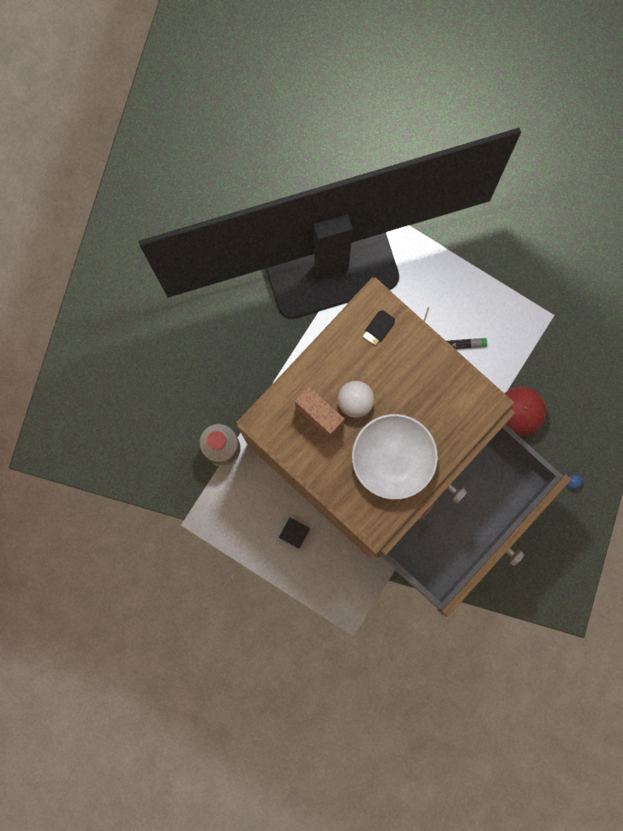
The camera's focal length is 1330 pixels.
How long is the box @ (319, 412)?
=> 0.07 m
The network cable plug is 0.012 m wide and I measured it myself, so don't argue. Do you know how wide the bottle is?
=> 0.06 m
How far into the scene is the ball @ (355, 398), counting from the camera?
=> 1.93 m
